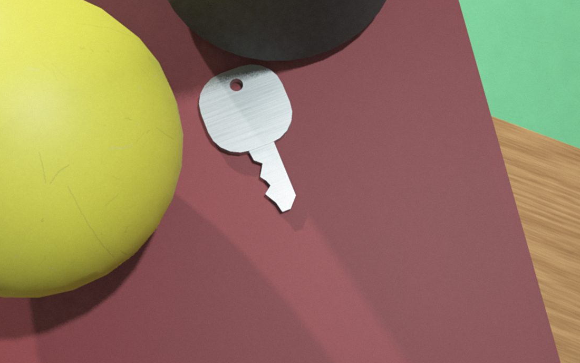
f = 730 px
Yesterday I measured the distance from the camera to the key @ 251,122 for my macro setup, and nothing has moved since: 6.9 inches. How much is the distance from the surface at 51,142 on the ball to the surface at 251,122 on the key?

It comes to 2.6 inches.

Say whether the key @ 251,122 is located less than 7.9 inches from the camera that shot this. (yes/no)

yes

